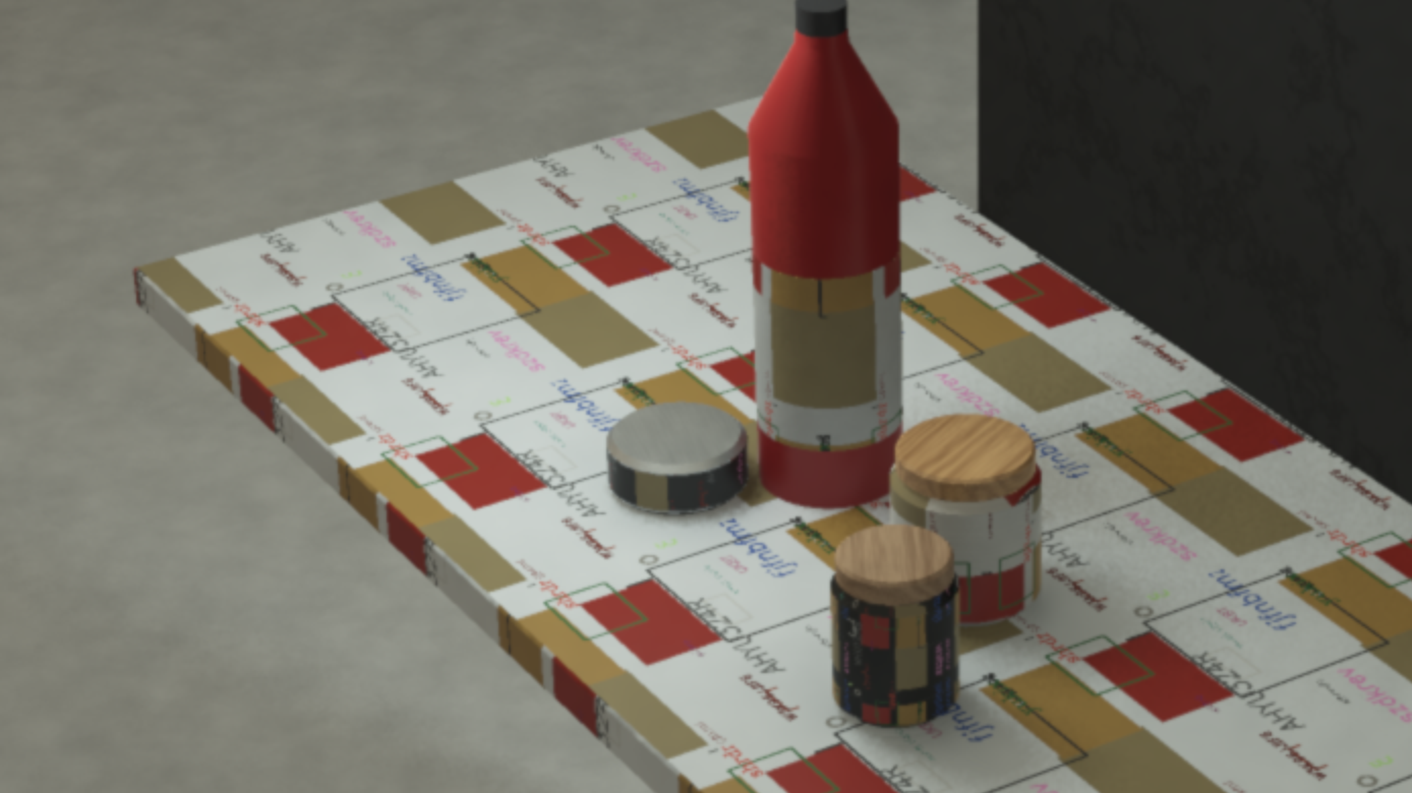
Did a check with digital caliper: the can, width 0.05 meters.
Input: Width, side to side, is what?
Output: 0.05 meters
